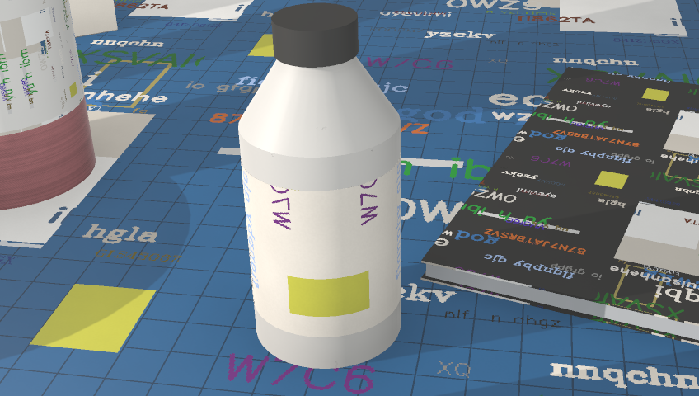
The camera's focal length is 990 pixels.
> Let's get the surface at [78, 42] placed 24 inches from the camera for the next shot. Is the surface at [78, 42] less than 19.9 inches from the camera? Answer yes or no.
No
